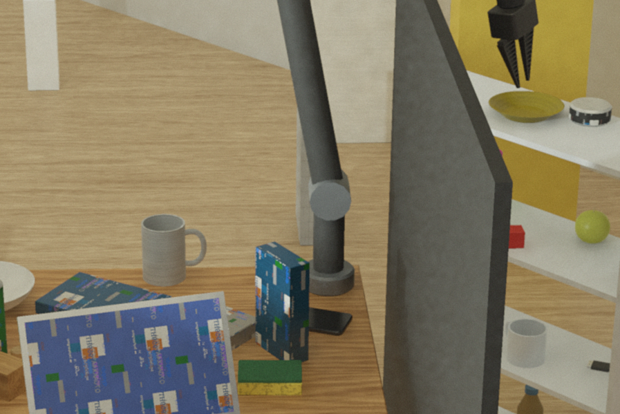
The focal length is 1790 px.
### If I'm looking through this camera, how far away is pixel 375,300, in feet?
15.3 feet

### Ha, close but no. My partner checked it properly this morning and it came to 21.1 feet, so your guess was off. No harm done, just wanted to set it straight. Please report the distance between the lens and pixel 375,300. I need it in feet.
21.1 feet

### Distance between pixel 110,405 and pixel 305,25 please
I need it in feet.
3.1 feet

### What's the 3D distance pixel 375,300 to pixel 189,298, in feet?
9.4 feet

